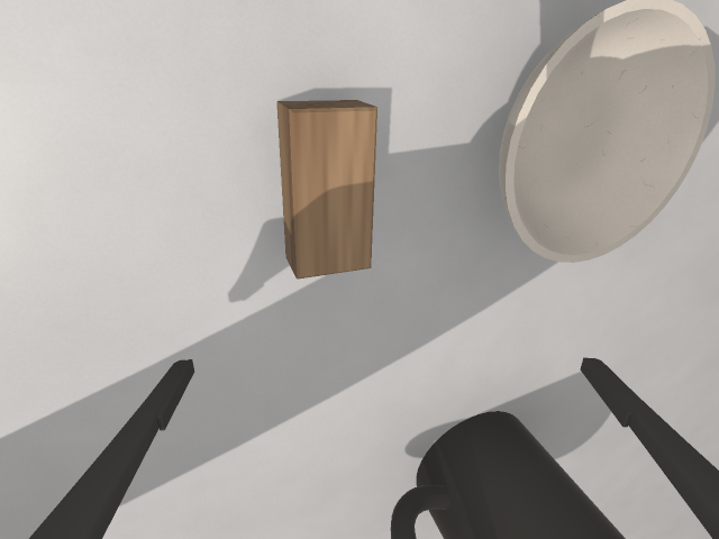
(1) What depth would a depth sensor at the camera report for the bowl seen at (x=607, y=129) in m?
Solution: I'd say 0.163 m.
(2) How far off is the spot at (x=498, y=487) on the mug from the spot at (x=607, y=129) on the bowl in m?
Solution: 0.15 m
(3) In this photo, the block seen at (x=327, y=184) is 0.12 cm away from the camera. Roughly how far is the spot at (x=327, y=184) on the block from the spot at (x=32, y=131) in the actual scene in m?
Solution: Roughly 0.072 m in a straight line.
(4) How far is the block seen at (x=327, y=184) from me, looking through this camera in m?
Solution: Roughly 0.12 m. The 0.12 cm figure must have the wrong number or unit.
